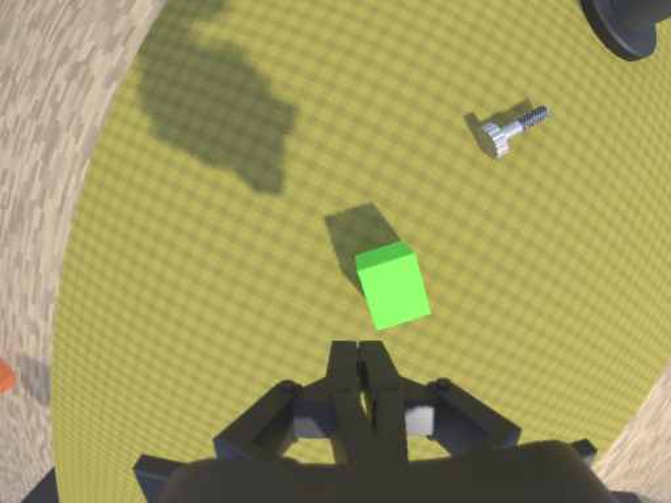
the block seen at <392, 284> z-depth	18.7cm
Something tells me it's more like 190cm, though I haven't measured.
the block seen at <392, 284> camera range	18.7cm
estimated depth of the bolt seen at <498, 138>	19.2cm
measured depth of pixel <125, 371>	25.6cm
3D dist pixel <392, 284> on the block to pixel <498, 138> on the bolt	11.7cm
